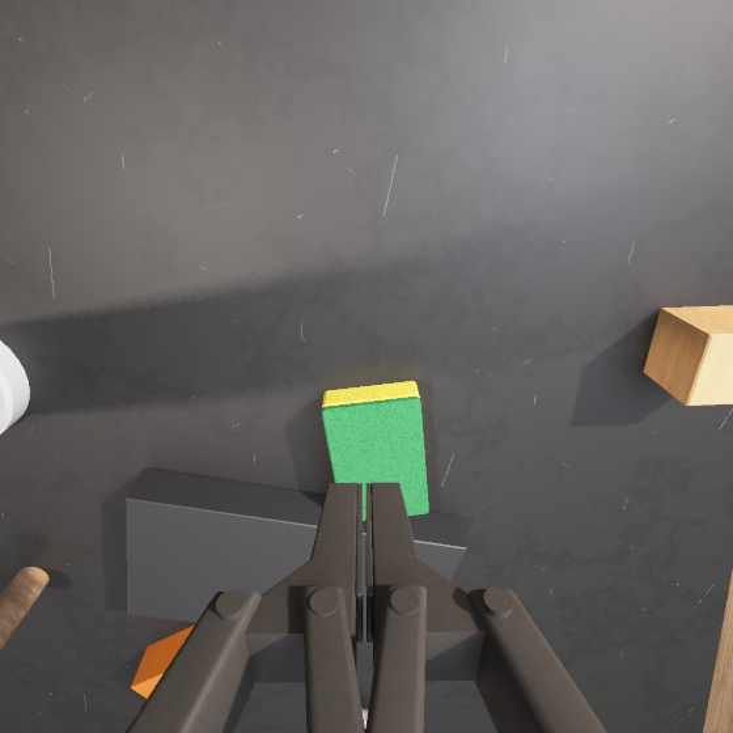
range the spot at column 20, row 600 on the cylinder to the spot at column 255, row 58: 0.433 meters
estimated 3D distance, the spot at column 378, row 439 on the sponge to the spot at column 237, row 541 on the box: 0.136 meters
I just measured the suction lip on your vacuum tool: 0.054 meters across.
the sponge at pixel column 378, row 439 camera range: 0.305 meters
